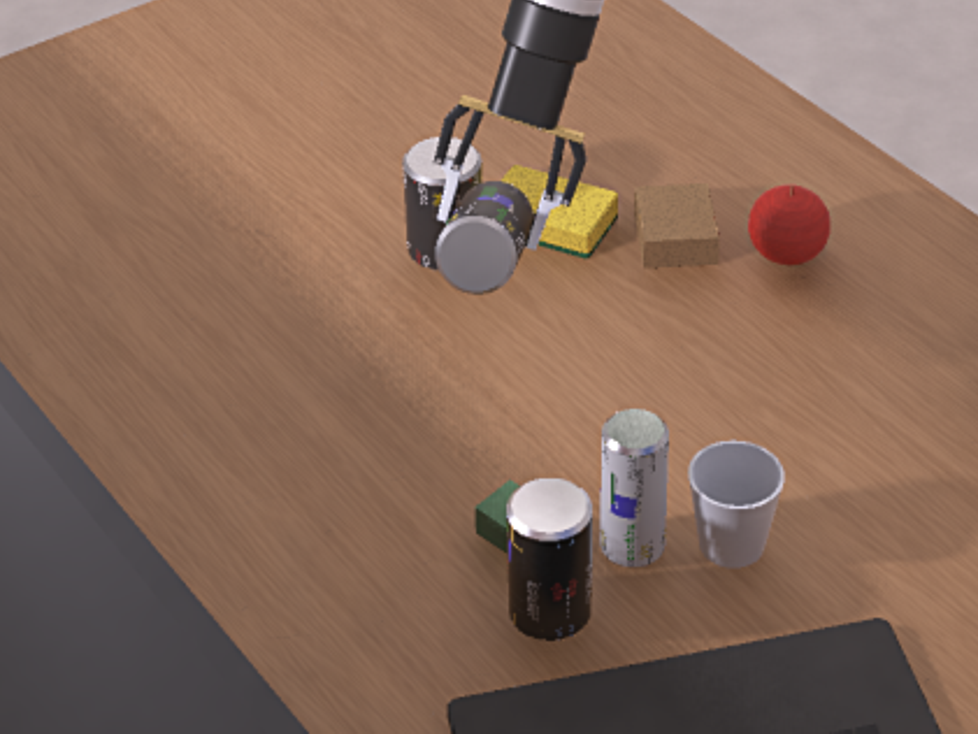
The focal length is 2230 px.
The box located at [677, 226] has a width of 7 centimeters.
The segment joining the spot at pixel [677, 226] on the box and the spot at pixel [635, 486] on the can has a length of 42 centimeters.
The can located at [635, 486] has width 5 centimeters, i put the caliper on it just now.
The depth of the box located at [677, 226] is 213 centimeters.
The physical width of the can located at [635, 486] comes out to 5 centimeters.
